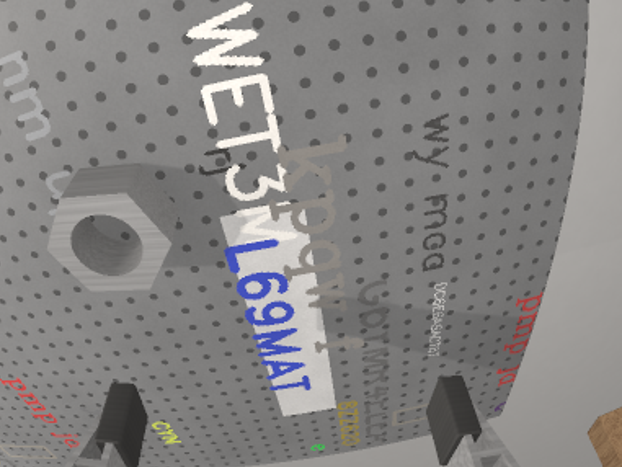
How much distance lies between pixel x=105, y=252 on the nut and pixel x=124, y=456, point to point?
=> Between pixel x=105, y=252 on the nut and pixel x=124, y=456, the distance is 61mm.
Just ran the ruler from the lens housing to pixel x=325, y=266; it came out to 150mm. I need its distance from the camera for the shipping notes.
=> The camera depth at pixel x=325, y=266 is 150mm.
